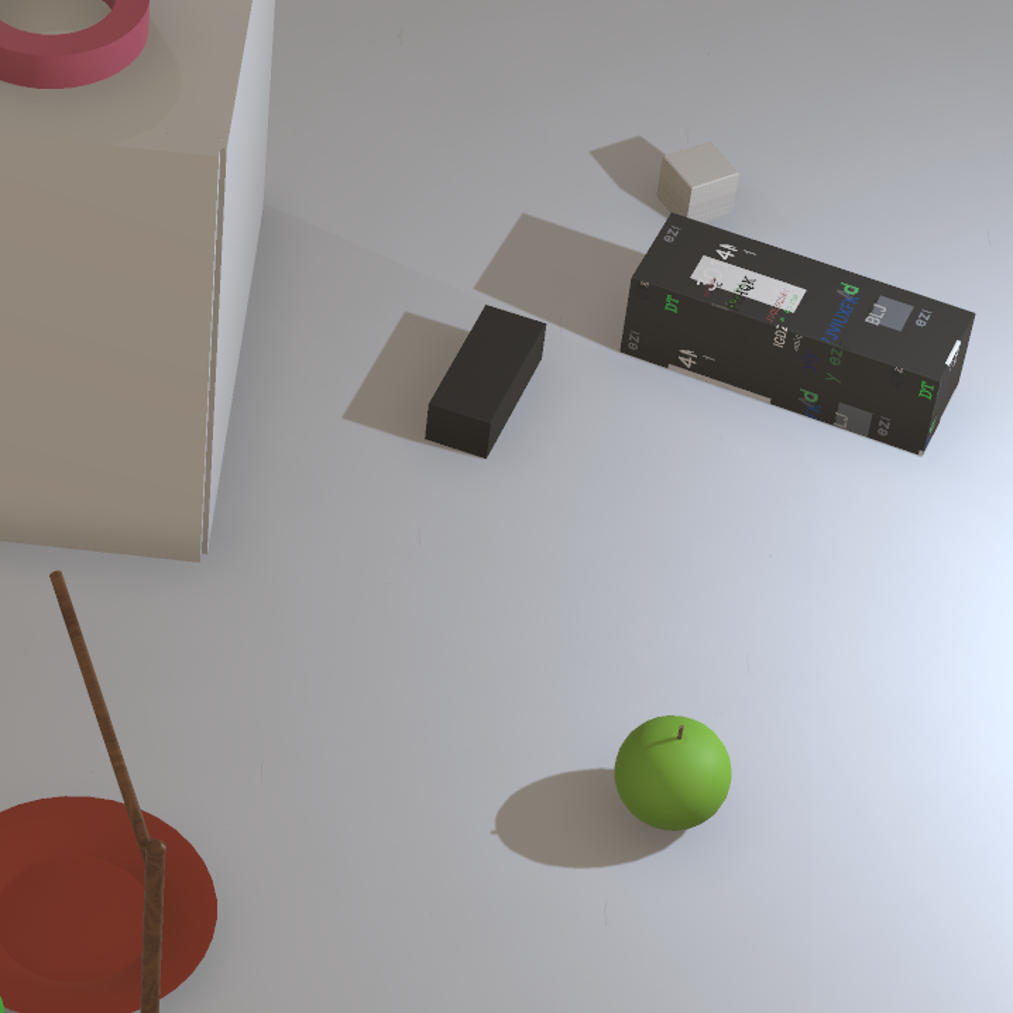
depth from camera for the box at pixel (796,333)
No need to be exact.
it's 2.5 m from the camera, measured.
The camera is separated from the box at pixel (796,333) by 2.5 m.
